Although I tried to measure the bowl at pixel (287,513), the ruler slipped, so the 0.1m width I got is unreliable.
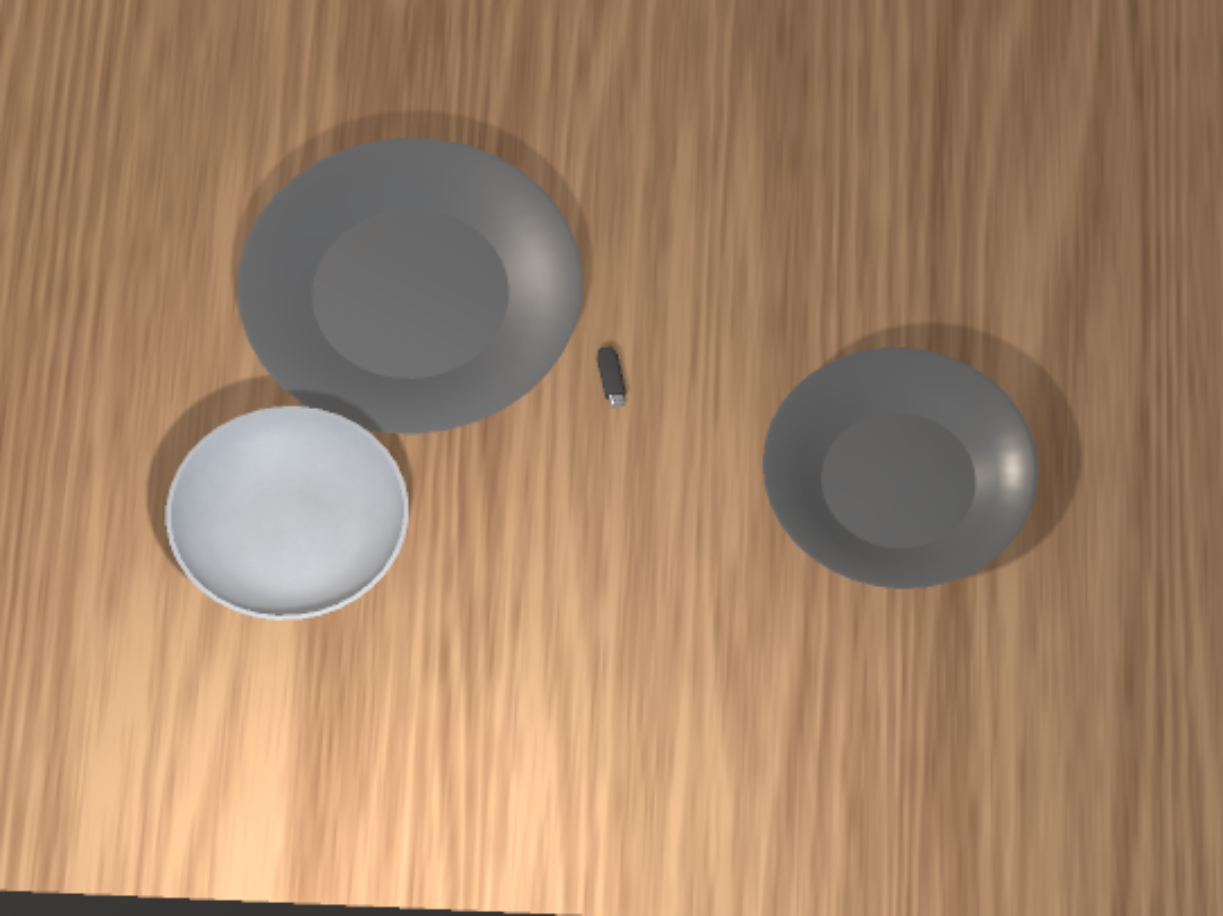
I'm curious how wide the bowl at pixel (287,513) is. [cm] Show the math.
Distance ~ 302.4 cm
Edge pixels: (168, 513), (407, 513)
Apparent size = 407 - 168 = 239 px
Focal length ~ 5040 px
Physical size = distance * apparent size / focal length = 302.4 * 239 / 5040 = 14.3 cm
